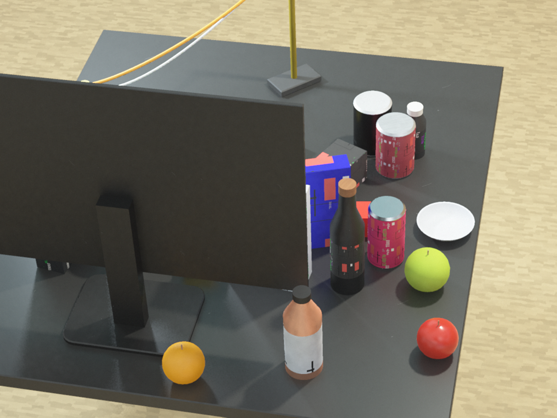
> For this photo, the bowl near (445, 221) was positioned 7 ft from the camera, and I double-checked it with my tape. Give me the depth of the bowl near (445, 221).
7 ft
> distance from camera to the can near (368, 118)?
7.2 ft
